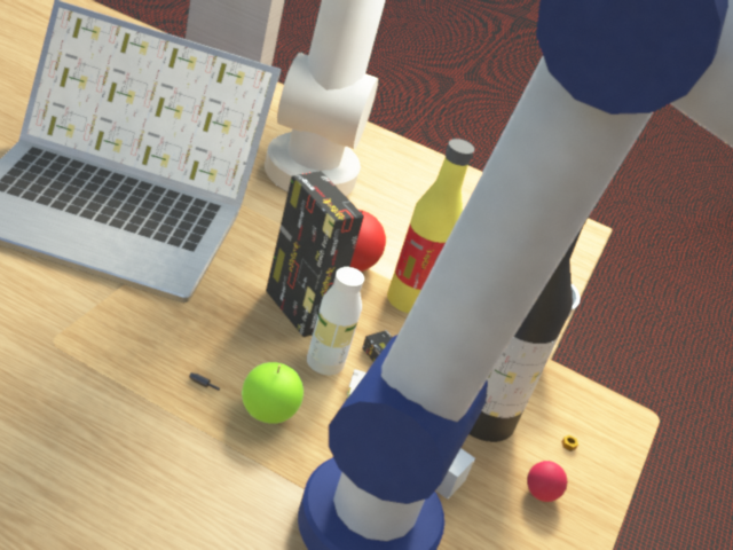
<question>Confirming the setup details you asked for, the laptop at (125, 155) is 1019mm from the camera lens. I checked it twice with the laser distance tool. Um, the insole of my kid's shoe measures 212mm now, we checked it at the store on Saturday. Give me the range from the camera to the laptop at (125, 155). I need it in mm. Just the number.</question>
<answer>1019</answer>
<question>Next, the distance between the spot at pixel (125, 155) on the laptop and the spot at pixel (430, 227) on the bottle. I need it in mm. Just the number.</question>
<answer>332</answer>
